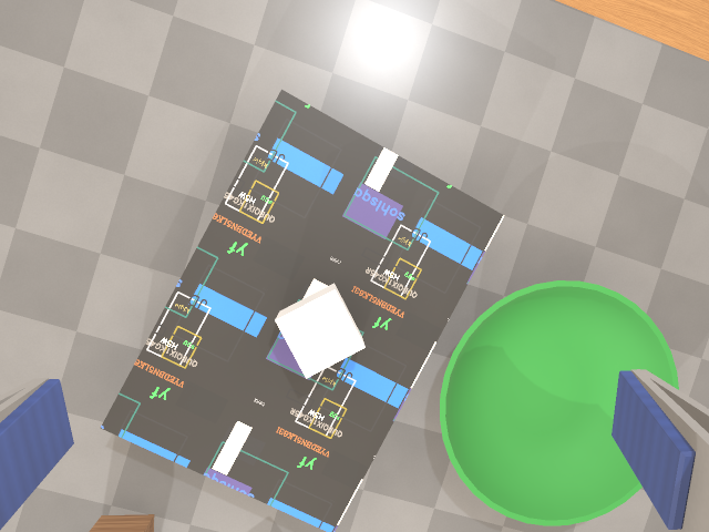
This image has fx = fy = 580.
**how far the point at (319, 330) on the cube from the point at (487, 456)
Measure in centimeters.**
About 12.8 centimetres apart.

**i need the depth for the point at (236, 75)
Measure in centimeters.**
Looks like 29.8 centimetres.

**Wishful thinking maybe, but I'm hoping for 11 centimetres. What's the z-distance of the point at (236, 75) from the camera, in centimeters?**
I'd estimate 29.8 centimetres.

